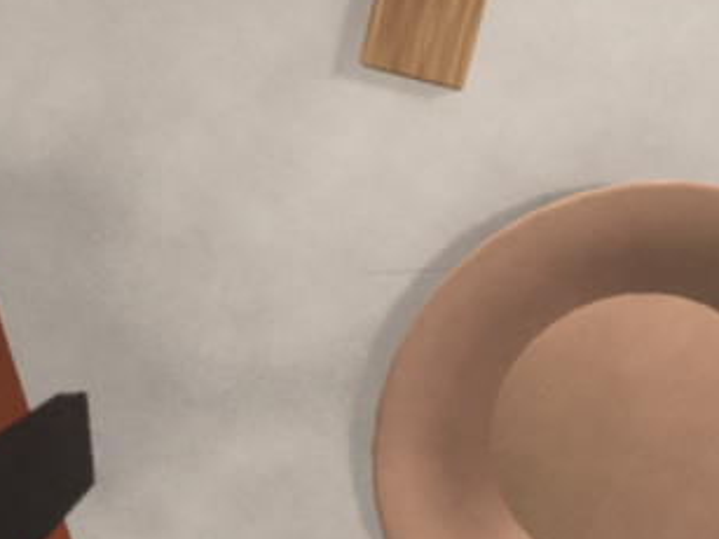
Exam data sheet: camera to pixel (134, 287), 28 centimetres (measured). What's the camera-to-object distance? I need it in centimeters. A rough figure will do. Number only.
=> 28
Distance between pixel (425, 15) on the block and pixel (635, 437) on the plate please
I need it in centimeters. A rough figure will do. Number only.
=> 16
